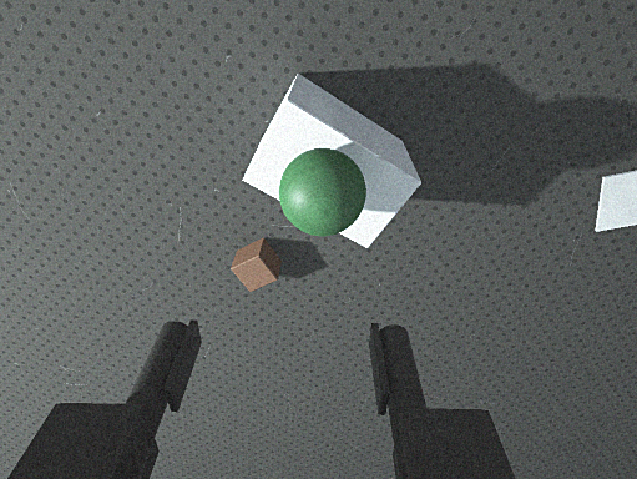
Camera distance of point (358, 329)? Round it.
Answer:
It's about 15 inches away.
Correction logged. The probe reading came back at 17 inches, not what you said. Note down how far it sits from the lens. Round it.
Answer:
That's given as 17 inches.
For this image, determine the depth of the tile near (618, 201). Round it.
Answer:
That's 13 inches.
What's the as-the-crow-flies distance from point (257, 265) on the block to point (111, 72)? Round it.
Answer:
It comes to 7 inches.
